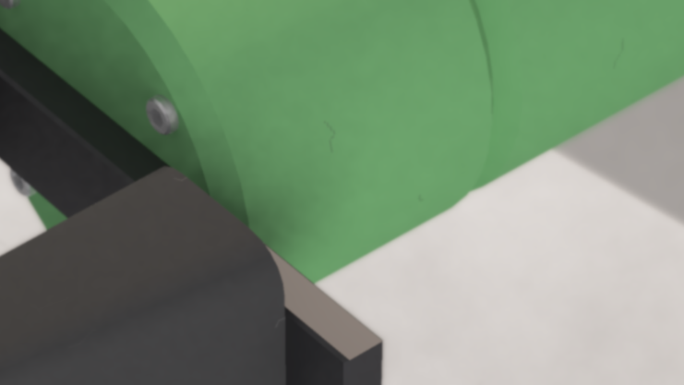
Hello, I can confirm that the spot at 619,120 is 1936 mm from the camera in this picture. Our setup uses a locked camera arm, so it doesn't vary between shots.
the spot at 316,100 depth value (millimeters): 331
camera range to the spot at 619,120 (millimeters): 1936
